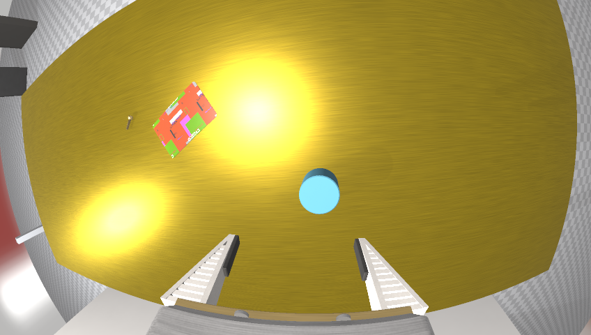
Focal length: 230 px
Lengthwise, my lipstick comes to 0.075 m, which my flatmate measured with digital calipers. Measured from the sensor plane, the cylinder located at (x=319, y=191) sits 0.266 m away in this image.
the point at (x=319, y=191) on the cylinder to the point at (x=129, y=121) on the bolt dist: 0.329 m.
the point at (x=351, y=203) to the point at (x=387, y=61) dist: 0.193 m.
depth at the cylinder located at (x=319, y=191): 0.266 m.
